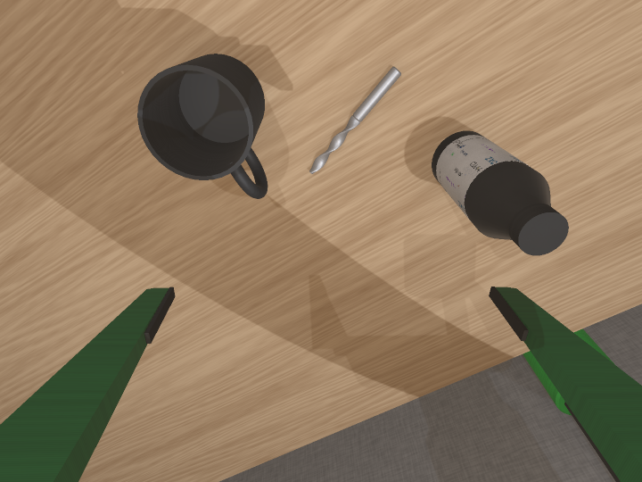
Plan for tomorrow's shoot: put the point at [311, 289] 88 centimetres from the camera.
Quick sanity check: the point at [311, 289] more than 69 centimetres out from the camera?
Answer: no
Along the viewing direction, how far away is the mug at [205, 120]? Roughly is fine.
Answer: About 33 centimetres from the camera.
